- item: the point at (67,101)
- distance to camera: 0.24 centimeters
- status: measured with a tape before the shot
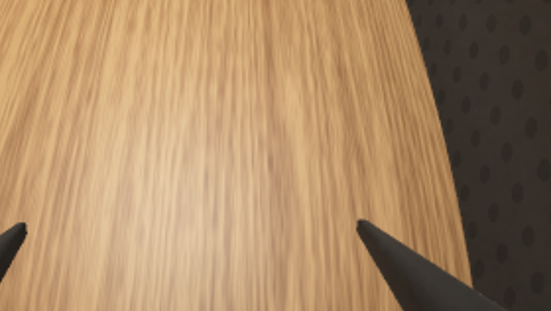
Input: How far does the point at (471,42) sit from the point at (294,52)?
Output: 31.4 centimeters or so.
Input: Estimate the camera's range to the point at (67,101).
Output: Roughly 51.2 centimeters. The 0.24 centimeters figure must have the wrong number or unit.
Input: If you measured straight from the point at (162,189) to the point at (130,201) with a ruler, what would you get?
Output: Approximately 3.3 centimeters.
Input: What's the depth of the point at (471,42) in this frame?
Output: Estimated at 73.7 centimeters.
